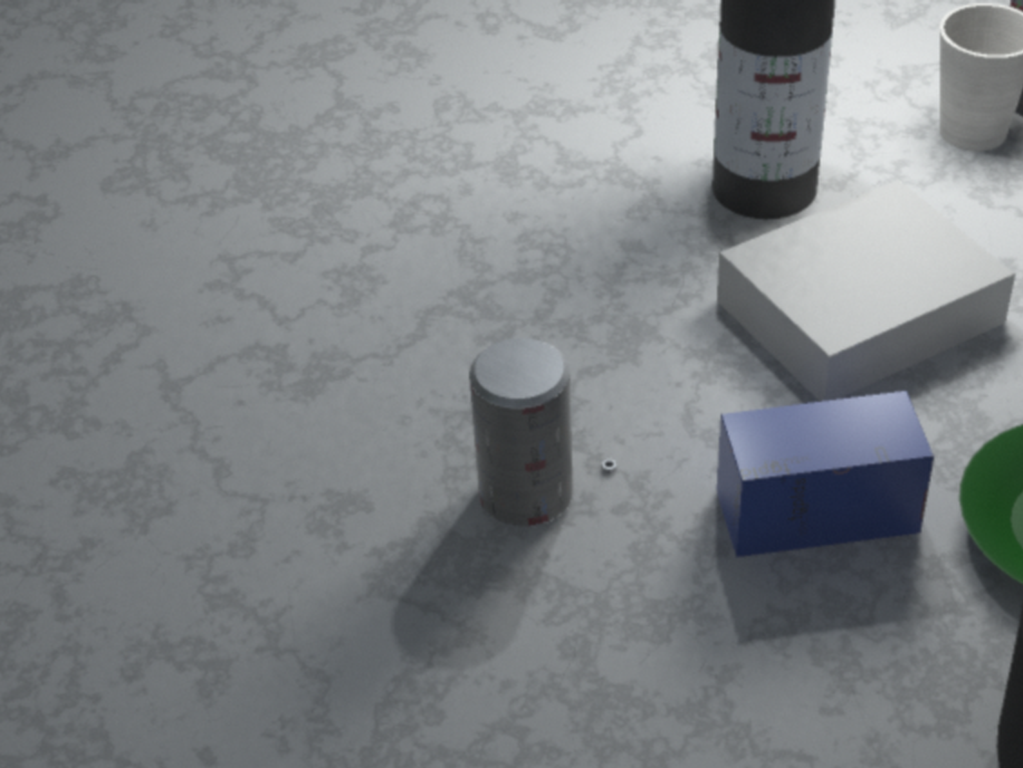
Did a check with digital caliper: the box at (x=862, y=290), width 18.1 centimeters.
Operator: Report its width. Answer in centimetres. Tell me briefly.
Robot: 18.1 centimeters
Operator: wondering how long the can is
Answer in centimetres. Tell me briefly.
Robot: 13.1 centimeters.
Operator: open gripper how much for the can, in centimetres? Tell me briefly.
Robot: 6.3 centimeters wide.
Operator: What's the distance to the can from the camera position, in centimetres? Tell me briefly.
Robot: Depth: 116.1 centimeters.
